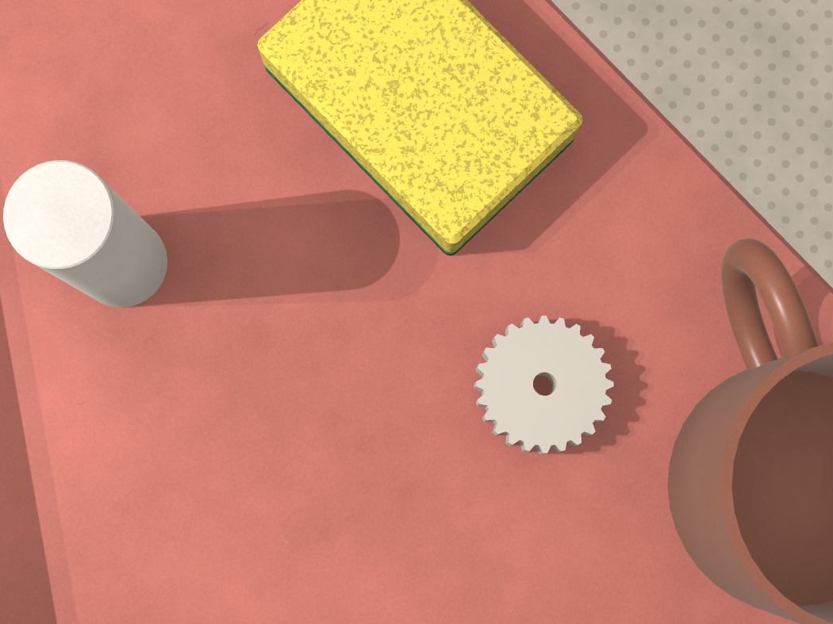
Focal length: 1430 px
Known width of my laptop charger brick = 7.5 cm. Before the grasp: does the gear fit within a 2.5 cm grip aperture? no
